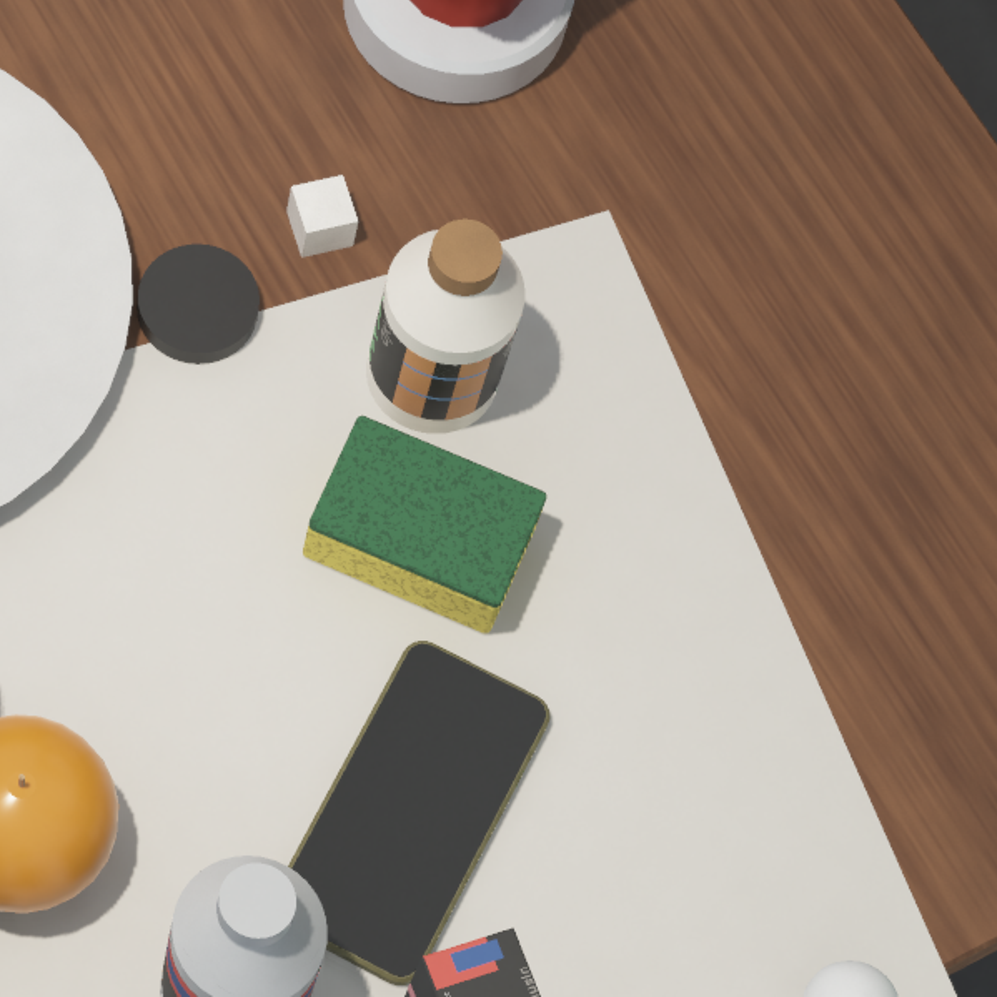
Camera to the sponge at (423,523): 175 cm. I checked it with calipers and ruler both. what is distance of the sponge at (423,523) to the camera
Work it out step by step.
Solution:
Depth = 175.0 cm, as given
So the depth is 175.0 cm.
